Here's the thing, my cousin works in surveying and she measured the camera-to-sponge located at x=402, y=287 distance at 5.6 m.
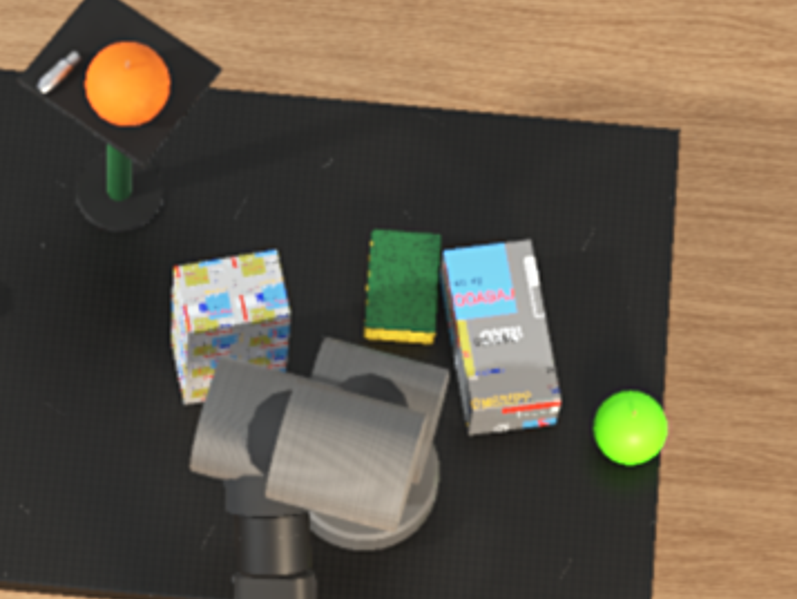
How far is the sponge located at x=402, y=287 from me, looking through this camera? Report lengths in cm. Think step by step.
Depth ≈ 560.0 cm (your figure)
There's nothing to calculate: the depth is 560.0 cm.
